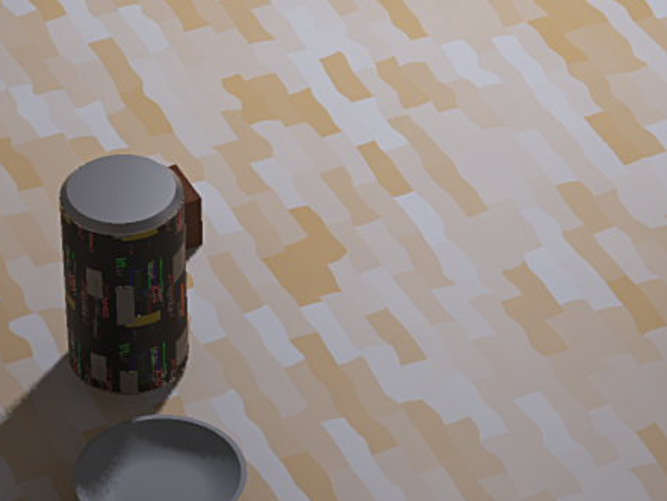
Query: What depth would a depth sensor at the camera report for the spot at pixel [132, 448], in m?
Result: That's 2.01 m.
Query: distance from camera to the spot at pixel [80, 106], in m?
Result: 2.25 m or so.
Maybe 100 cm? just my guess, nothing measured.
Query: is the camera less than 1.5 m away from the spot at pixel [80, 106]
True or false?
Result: false
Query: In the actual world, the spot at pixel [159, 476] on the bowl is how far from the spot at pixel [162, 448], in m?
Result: My estimate is 0.02 m.
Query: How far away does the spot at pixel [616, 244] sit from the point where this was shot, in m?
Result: That's 2.16 m.
